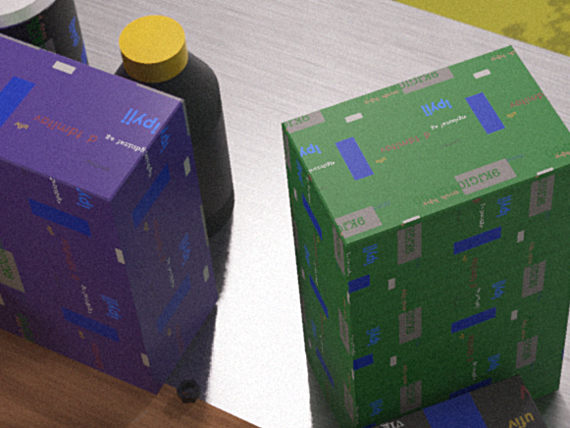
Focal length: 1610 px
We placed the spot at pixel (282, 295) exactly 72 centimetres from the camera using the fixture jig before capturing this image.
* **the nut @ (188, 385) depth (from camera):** 69 centimetres.
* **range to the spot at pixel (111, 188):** 58.7 centimetres.
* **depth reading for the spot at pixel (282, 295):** 72 centimetres.
